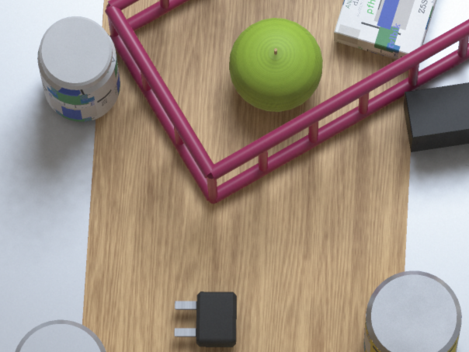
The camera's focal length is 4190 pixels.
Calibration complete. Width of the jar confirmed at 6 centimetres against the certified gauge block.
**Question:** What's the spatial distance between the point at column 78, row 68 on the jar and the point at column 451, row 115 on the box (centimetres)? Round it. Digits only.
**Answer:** 30

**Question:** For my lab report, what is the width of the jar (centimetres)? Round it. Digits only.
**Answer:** 6

